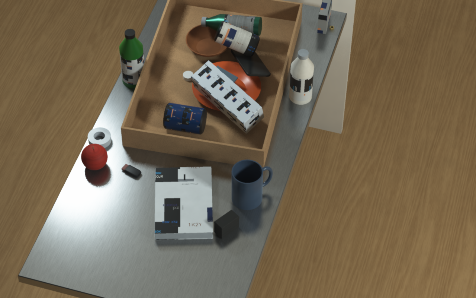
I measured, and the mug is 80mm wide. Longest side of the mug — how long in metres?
about 0.11 metres
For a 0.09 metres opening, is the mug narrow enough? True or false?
true
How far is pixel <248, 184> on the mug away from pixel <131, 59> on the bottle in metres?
about 0.48 metres
